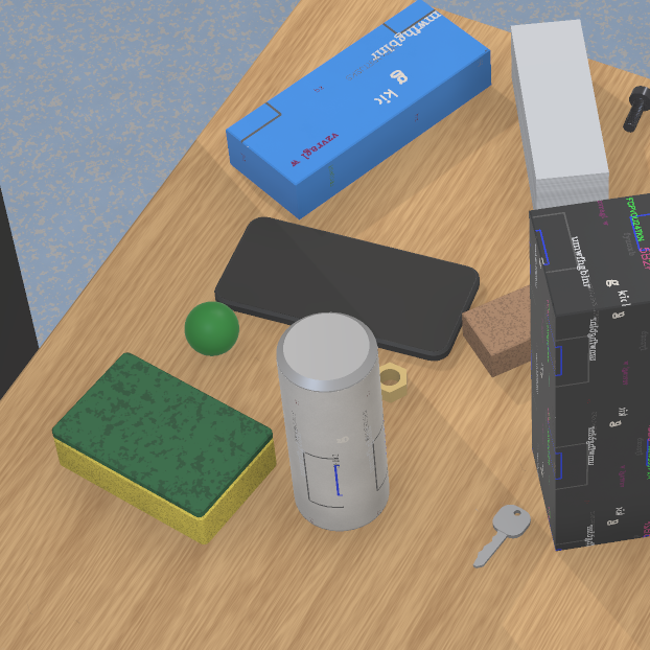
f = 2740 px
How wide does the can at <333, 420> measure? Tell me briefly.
Maybe 0.05 m.
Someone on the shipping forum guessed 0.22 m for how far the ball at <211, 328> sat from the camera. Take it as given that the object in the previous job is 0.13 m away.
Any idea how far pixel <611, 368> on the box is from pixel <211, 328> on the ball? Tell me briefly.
Somewhere around 0.29 m.
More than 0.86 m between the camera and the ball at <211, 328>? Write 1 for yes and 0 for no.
1
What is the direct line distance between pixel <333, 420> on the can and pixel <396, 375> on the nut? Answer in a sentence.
I'd say 0.15 m.
